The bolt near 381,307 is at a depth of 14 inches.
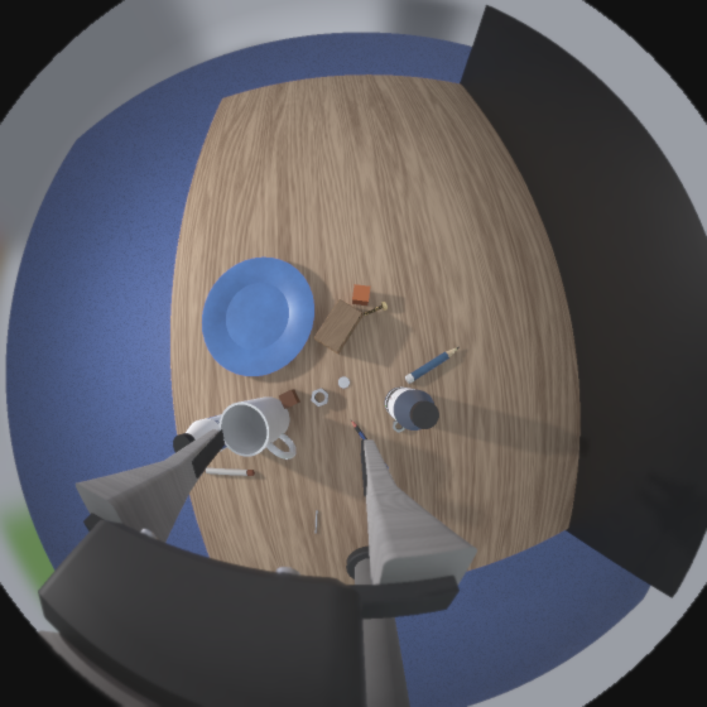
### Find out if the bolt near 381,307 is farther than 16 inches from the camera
No.

